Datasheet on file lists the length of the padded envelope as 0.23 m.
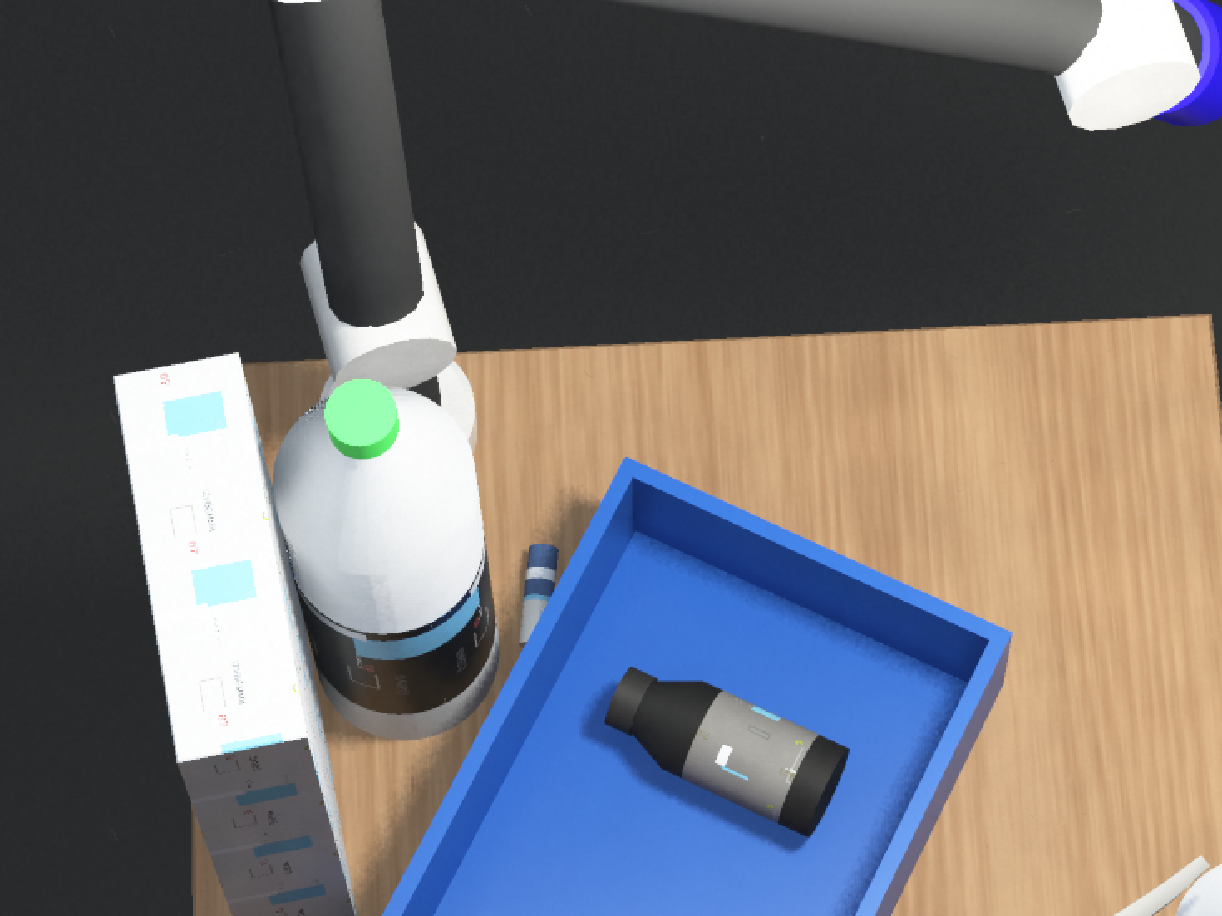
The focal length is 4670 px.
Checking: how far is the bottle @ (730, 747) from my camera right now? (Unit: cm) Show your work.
Actual span ≈ 11.2 cm
Opposite edges: (616, 693), (831, 794)
Span in the image = √((831 − 616)² + (794 − 693)²) = 238 px
Depth = focal length × actual span / span in the image = 4670 × 11.2 / 238 = 219.8 cm
